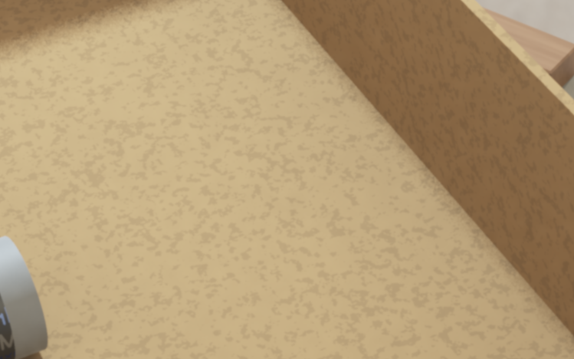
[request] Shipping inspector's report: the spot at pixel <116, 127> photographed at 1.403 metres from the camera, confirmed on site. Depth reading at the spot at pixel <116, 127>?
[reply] 1.403 metres
